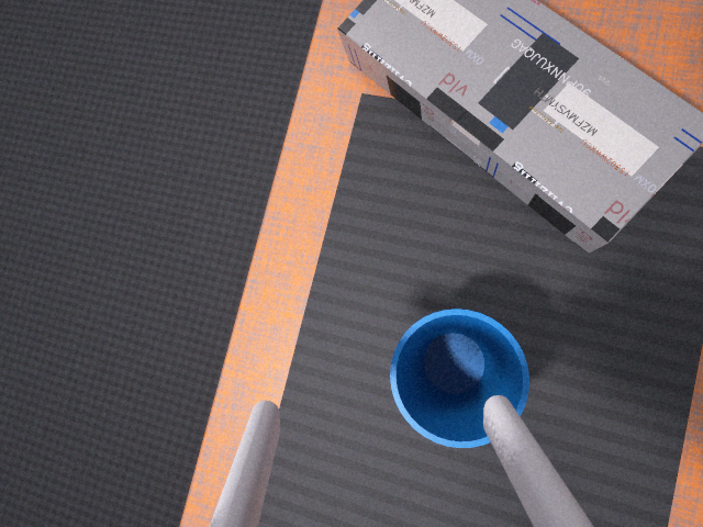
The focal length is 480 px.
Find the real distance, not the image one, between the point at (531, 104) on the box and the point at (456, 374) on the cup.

0.184 m.

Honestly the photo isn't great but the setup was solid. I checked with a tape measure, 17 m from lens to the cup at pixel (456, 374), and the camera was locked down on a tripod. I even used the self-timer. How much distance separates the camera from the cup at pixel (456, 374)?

Roughly 0.332 m. The 17 m figure must have the wrong number or unit.

